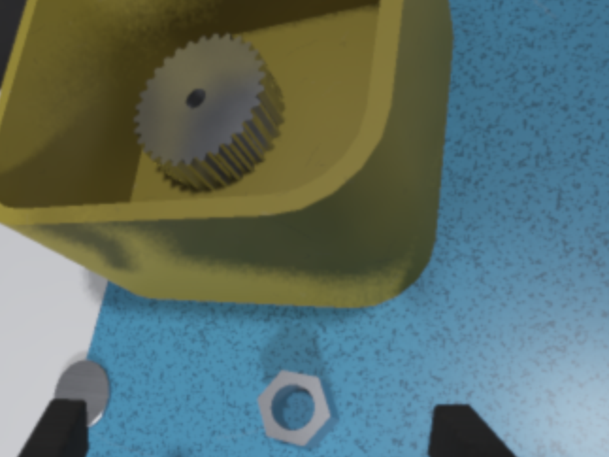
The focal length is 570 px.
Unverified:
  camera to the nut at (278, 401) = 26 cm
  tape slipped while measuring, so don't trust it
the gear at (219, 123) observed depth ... 19.1 cm.
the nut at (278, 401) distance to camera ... 16.3 cm.
